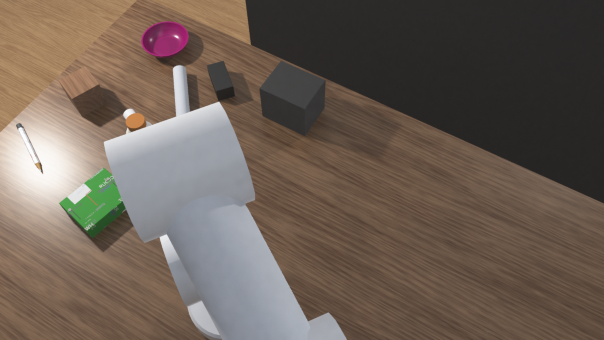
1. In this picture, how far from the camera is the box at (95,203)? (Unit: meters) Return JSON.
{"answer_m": 0.922}
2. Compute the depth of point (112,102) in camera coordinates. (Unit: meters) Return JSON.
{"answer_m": 1.06}
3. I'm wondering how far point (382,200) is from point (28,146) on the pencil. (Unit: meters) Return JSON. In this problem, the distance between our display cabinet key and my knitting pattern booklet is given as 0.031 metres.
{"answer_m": 0.622}
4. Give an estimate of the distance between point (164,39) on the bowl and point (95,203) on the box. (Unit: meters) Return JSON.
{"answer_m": 0.383}
